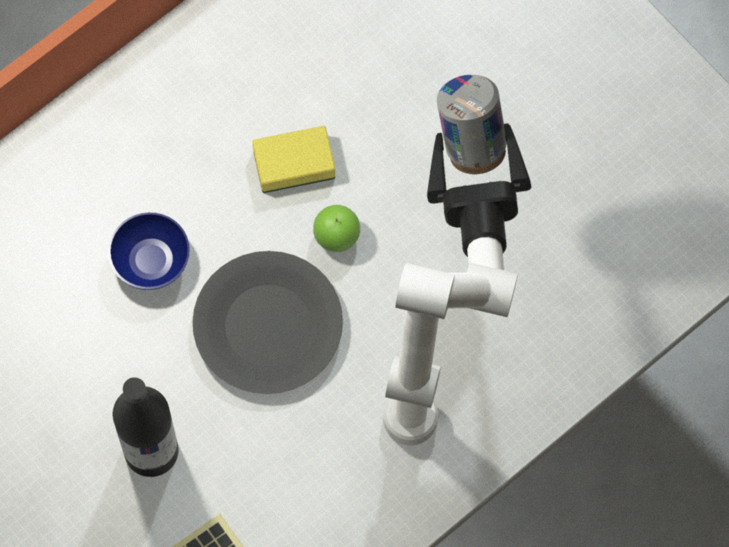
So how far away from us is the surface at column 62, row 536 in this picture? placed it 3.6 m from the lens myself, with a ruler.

3.6 m.

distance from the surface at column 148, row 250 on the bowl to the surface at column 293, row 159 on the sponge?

0.24 m.

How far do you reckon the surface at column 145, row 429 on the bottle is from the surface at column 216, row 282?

0.33 m.

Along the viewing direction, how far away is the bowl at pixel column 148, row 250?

3.73 m.

